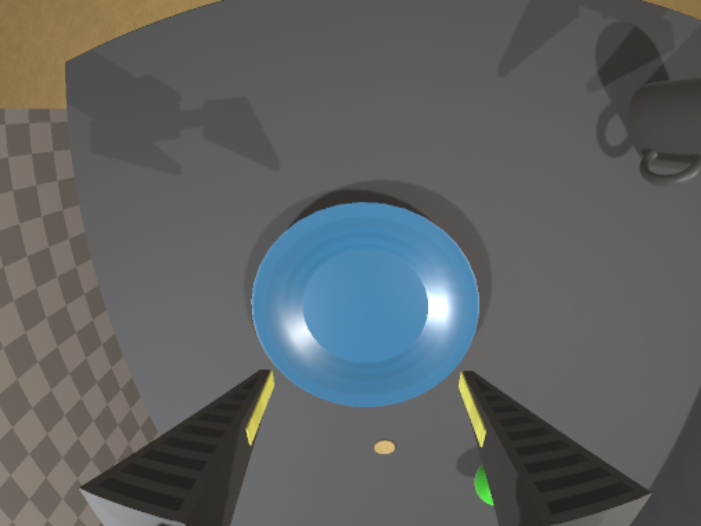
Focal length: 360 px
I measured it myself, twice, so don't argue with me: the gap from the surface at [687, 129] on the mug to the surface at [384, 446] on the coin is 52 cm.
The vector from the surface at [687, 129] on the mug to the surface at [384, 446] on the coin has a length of 52 cm.
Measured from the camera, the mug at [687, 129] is 21.5 cm away.
